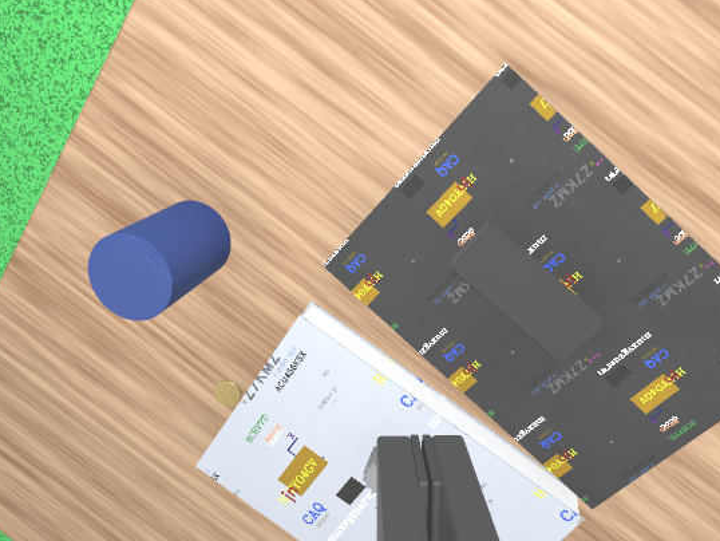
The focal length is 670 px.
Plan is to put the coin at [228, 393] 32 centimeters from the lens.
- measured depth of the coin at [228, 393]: 42 centimeters
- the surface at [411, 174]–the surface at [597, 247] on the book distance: 10 centimeters
